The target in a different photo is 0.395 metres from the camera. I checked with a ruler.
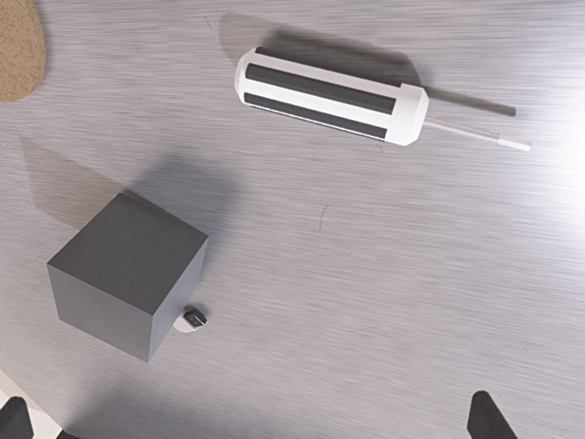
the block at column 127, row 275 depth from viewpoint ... 0.208 metres.
